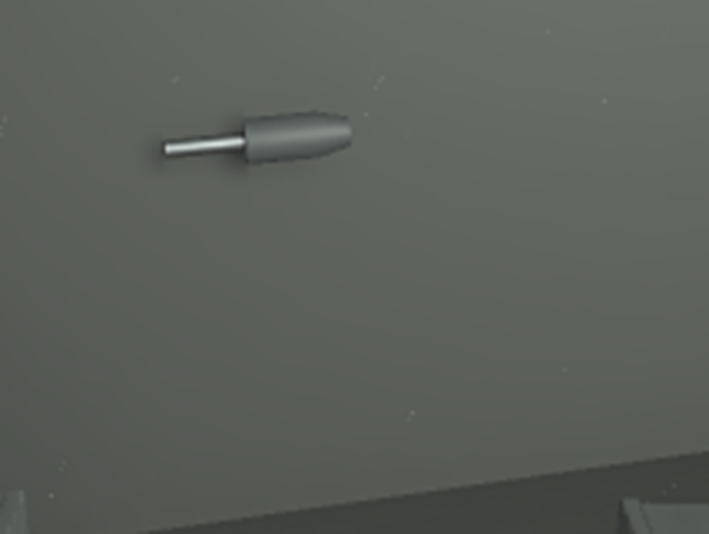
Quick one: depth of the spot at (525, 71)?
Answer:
277mm
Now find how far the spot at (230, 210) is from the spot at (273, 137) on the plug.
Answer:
24mm
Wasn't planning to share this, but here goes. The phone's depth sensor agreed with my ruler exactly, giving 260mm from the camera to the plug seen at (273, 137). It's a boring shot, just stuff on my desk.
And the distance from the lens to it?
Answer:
260mm
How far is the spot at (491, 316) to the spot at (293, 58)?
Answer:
77mm
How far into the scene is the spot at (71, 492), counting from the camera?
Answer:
293mm
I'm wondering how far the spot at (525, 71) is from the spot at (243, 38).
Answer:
63mm
